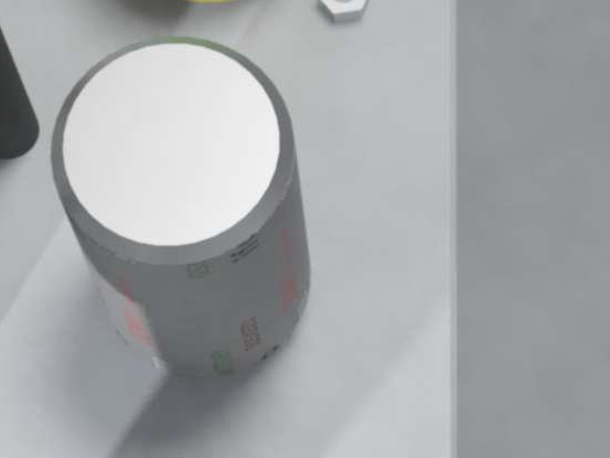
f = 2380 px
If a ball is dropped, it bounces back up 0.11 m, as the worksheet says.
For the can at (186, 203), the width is 0.06 m.
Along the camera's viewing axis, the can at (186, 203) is 0.63 m out.
